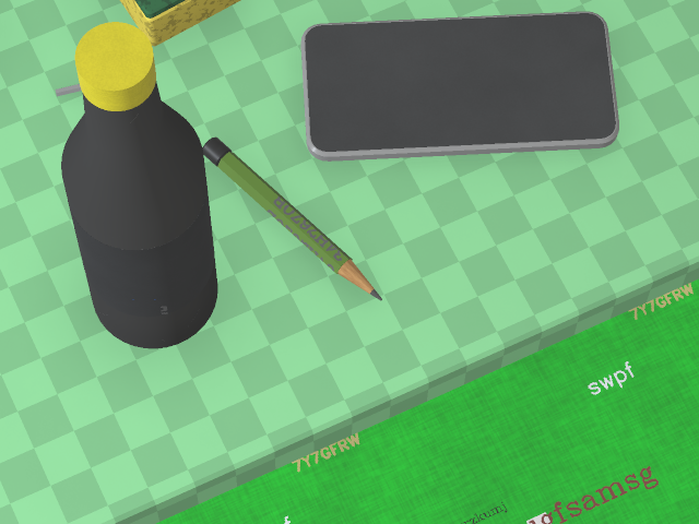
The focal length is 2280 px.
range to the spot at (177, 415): 1059 millimetres.
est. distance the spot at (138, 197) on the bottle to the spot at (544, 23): 288 millimetres.
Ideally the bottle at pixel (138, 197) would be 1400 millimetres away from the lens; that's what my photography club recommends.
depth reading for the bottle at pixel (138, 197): 932 millimetres.
